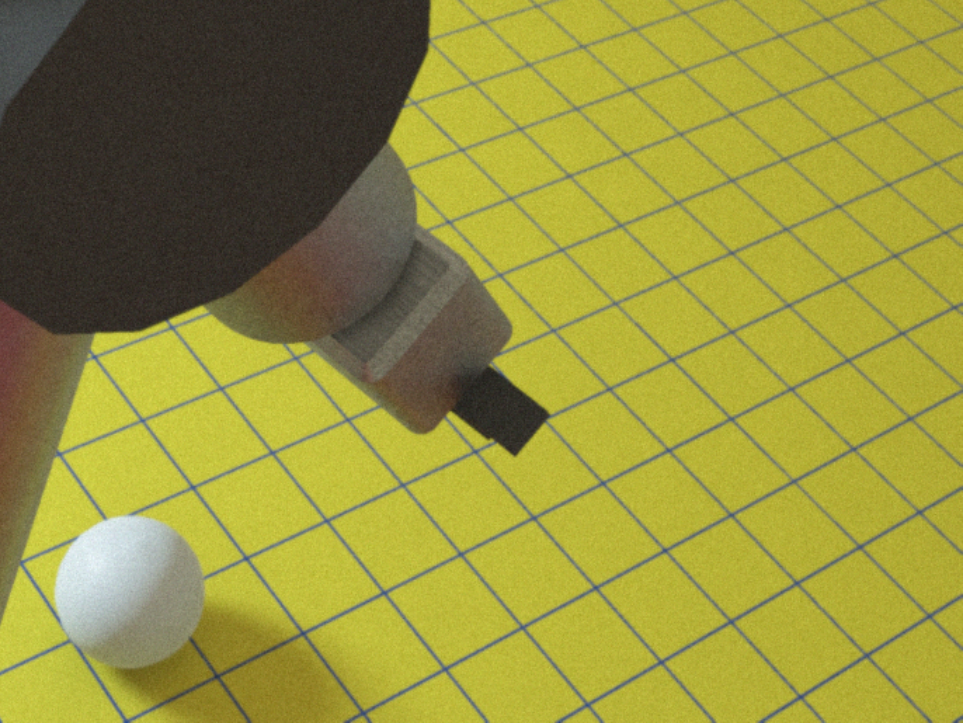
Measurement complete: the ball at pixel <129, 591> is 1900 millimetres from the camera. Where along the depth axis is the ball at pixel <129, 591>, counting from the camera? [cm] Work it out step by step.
Depth ≈ 190.0 cm (as stated)
So the depth is 190.0 cm.
